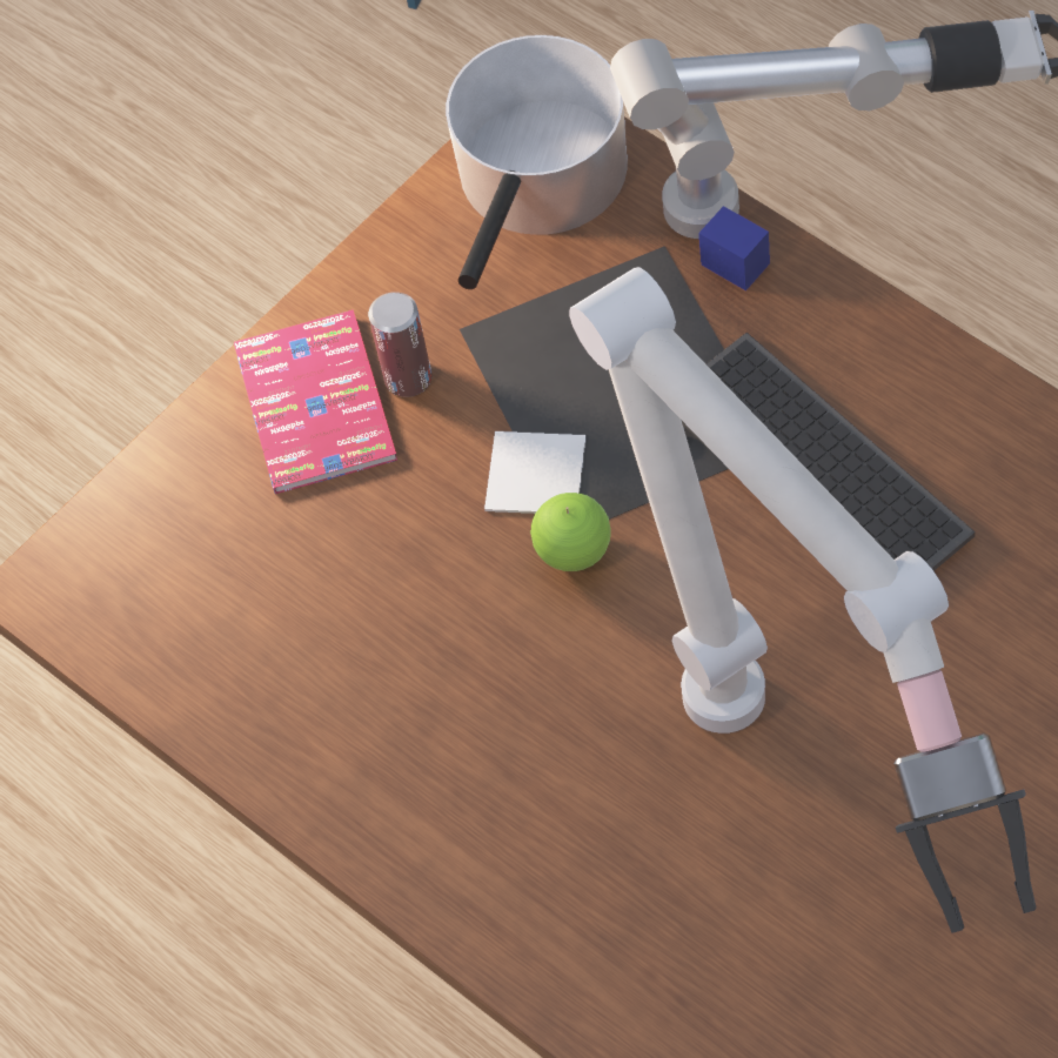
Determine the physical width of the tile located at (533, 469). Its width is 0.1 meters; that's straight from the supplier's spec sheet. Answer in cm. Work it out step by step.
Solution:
Actual size = 10.0 cm (your figure)
No estimate is needed, so the answer is 10.0 cm.
